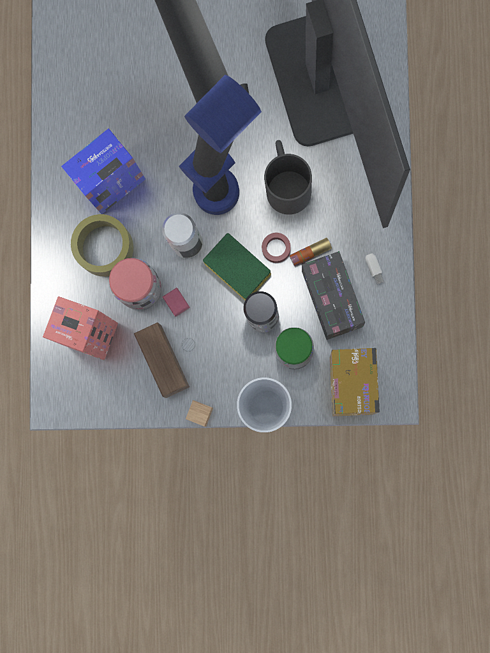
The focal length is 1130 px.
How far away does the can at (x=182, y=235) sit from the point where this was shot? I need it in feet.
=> approx. 5.8 ft
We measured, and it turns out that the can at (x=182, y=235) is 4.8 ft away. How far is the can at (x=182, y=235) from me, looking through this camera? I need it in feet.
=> 4.8 ft
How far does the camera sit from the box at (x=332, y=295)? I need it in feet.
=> approx. 4.9 ft
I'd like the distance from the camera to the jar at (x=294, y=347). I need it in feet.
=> approx. 4.8 ft
